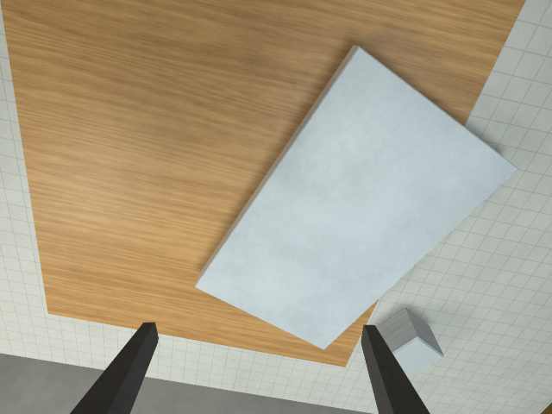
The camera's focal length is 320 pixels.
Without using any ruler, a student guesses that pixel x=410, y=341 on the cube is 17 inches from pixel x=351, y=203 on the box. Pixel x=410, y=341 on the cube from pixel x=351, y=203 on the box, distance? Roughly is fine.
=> 6 inches
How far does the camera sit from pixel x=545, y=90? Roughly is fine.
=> 9 inches
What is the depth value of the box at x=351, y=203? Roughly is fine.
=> 10 inches
